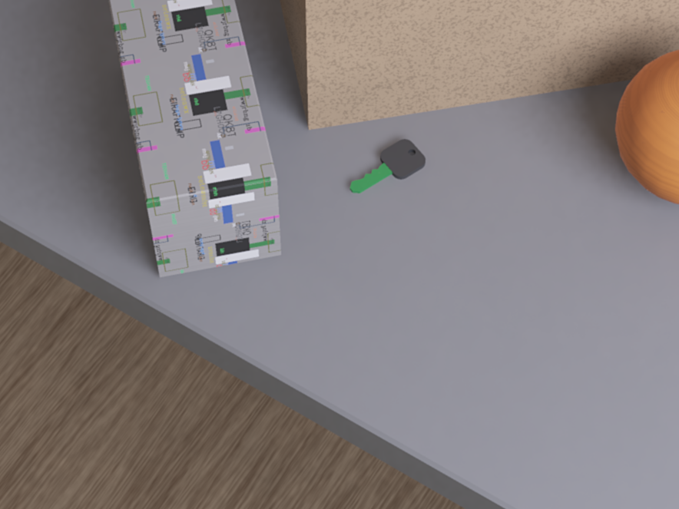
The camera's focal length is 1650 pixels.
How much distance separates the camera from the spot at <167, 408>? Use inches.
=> About 59.5 inches.
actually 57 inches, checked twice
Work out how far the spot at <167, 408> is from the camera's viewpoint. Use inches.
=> 57 inches.
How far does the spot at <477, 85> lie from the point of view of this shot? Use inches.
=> About 33.1 inches.
